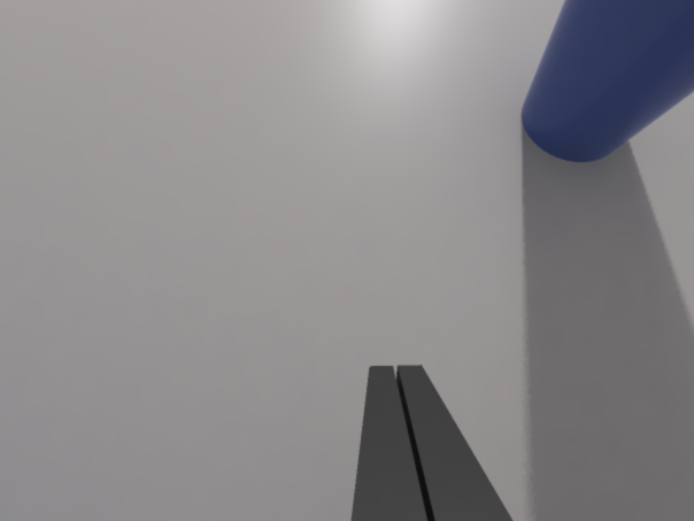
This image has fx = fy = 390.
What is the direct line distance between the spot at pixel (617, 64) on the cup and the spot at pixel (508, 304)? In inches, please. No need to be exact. 4 inches
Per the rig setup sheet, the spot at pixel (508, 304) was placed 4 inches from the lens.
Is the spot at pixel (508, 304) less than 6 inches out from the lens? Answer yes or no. yes
